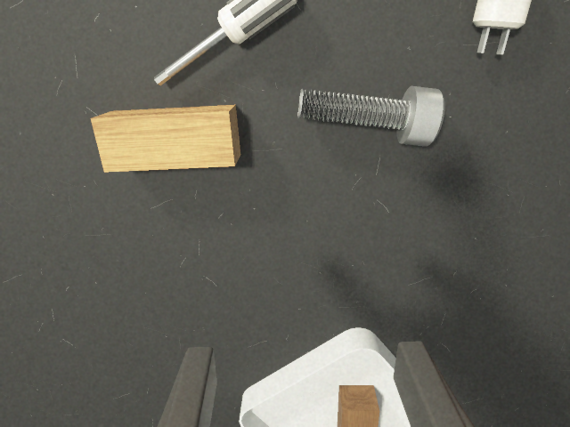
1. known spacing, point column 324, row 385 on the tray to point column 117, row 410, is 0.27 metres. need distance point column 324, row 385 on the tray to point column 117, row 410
0.27 metres
